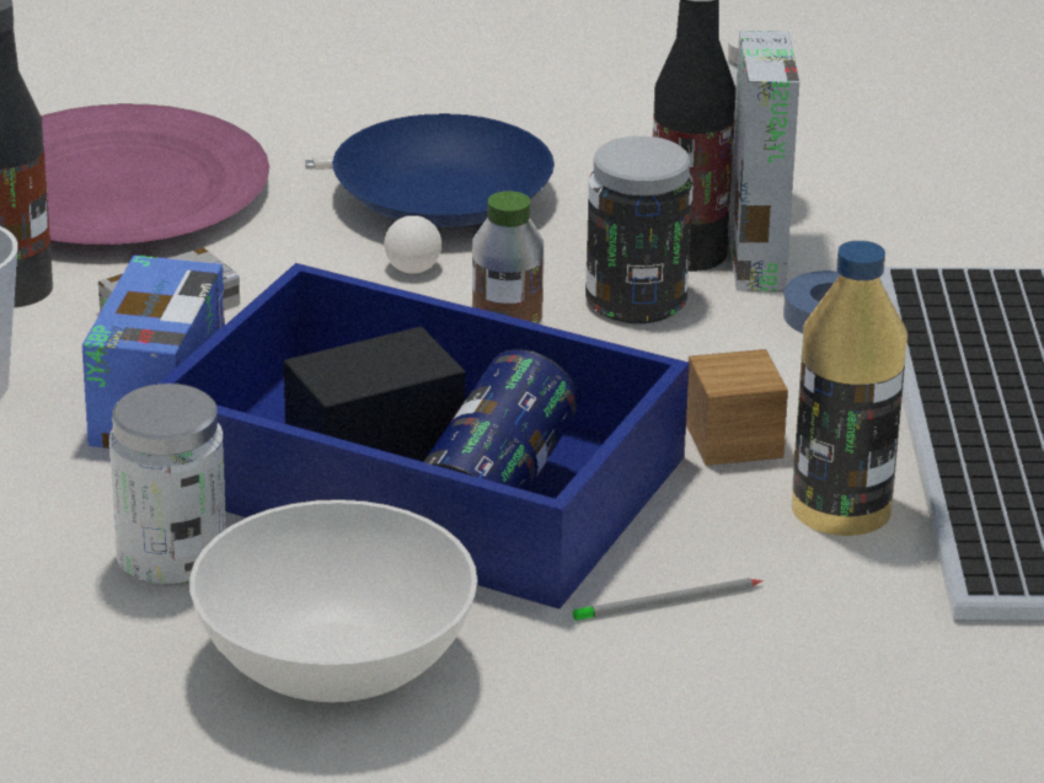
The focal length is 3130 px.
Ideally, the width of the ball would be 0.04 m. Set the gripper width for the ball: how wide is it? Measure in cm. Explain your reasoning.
Distance from the camera ≈ 231.8 cm
Edges: (385, 245), (440, 245)
Size in the image = 440 - 385 = 55 px
Actual size = distance from the camera × size in the image / focal length = 231.8 × 55 / 3130 = 4.1 cm
